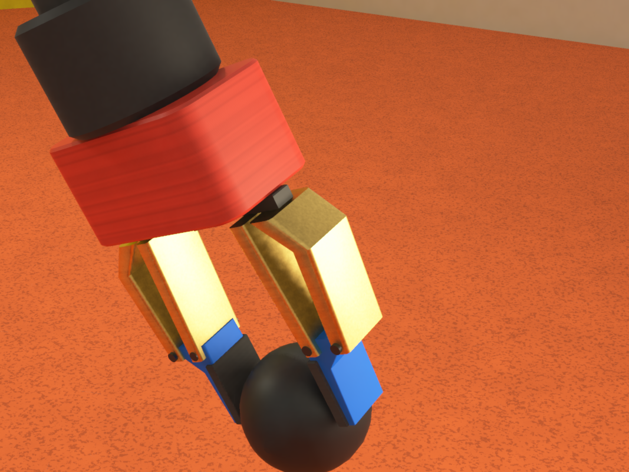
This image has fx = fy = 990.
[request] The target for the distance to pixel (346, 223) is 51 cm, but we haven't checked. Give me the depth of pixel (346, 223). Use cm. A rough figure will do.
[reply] ~37 cm
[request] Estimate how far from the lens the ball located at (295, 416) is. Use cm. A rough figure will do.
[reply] ~40 cm
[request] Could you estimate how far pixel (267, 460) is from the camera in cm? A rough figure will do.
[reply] ~41 cm
